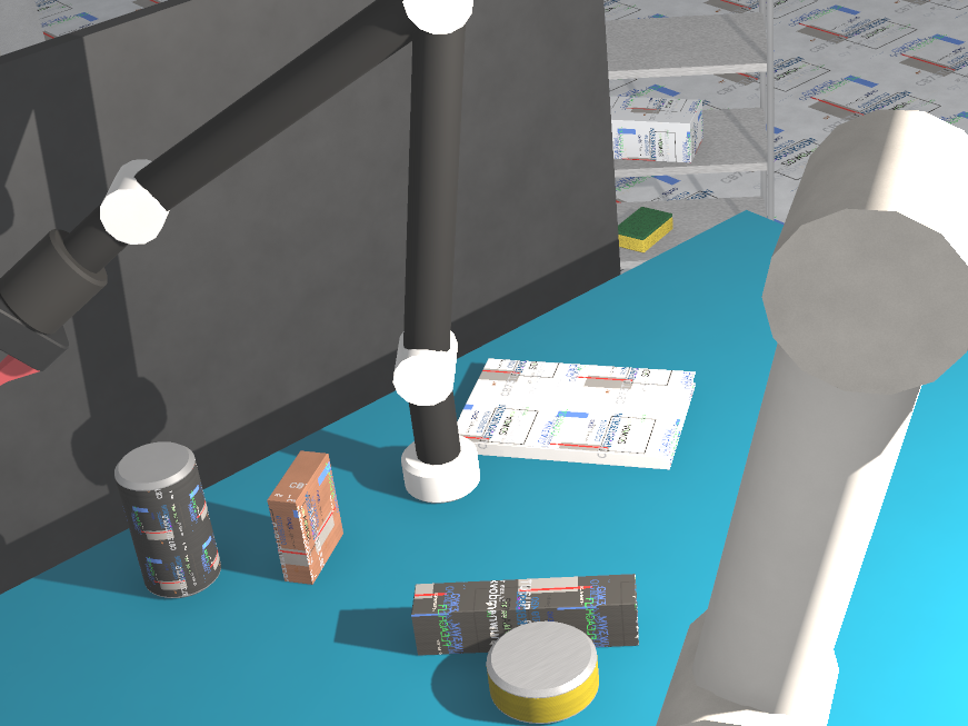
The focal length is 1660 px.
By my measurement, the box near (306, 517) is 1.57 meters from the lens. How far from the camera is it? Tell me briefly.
It's 1.57 meters, as stated.
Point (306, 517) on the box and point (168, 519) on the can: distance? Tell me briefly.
Straight line: 0.13 meters.
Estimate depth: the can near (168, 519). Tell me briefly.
Depth: 1.54 meters.
